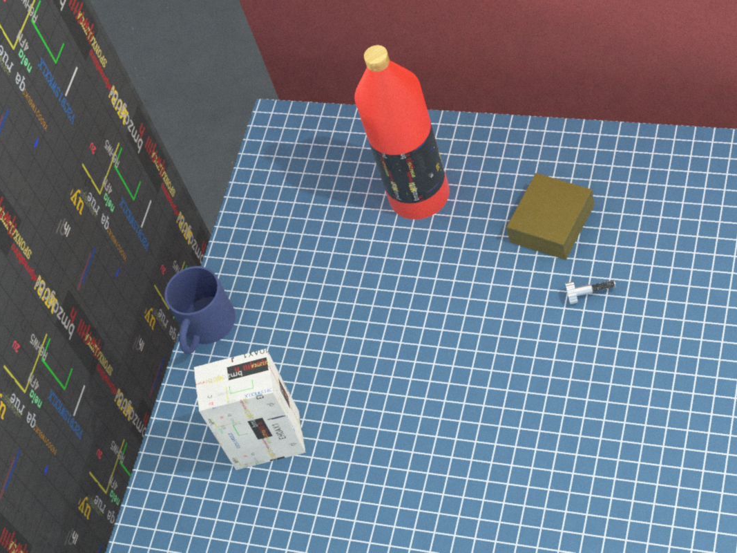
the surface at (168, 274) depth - 2.74 m.
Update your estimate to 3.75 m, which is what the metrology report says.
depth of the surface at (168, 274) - 3.75 m.
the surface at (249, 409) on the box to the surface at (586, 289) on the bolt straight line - 0.66 m.
